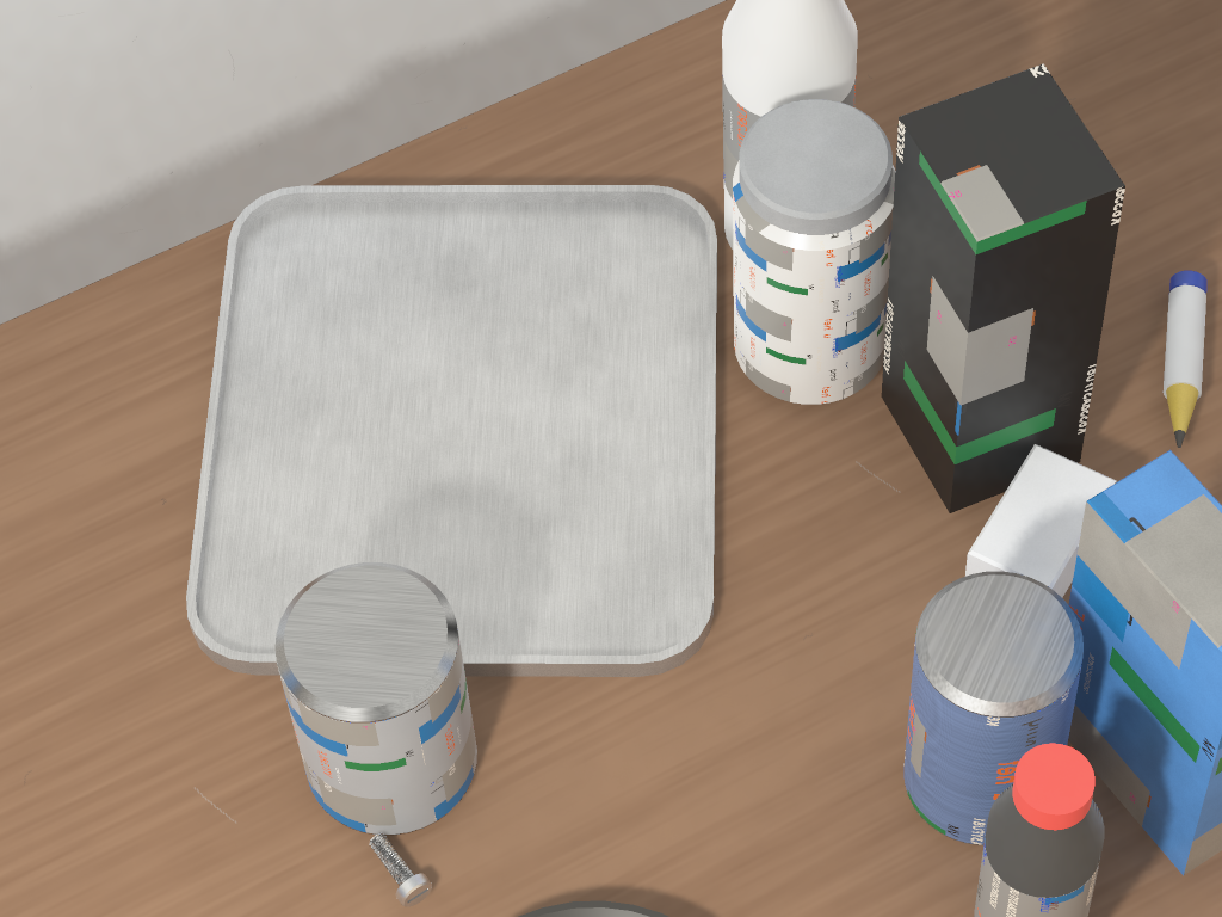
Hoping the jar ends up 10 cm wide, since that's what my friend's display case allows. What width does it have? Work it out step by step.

Depth ≈ 134.8 cm
Opposite edges: (733, 251), (889, 251)
Span in pixels = 889 − 733 = 156 px
Focal length ≈ 3080 px
Real span = depth × span in pixels / focal length = 134.8 × 156 / 3080 = 6.8 cm
